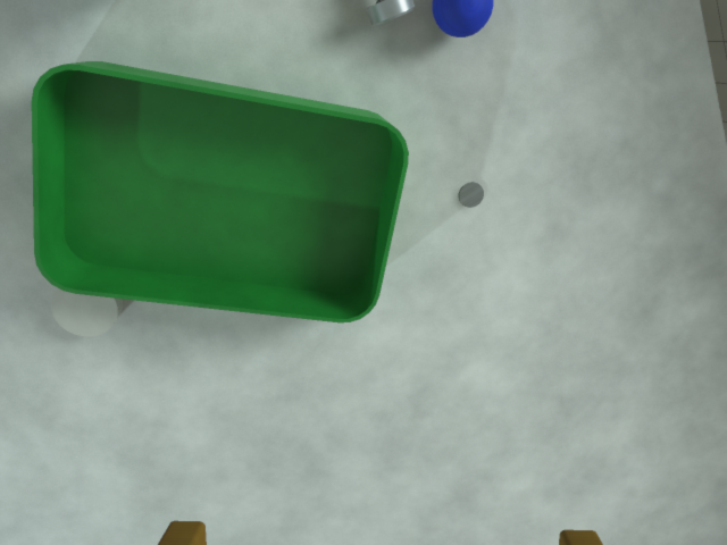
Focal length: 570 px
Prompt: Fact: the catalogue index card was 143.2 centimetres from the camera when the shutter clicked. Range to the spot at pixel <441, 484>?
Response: approx. 55.5 centimetres

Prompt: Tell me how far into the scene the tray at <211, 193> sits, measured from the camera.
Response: approx. 41.7 centimetres

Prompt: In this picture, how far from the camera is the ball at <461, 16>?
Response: approx. 36.1 centimetres

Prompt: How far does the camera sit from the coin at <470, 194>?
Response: approx. 44.5 centimetres

